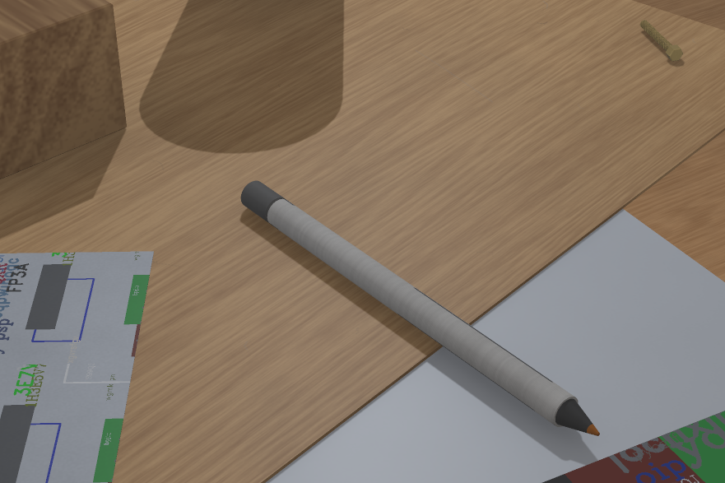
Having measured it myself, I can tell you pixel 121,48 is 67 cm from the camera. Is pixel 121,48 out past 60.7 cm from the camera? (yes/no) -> yes
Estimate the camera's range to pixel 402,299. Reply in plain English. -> The distance from the camera to pixel 402,299 is 50.3 cm.
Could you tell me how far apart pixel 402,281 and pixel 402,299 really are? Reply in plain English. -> A string stretched from pixel 402,281 to pixel 402,299 would measure 0.8 cm.
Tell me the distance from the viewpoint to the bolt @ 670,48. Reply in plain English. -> The range from the camera to the bolt @ 670,48 is 65.2 cm.
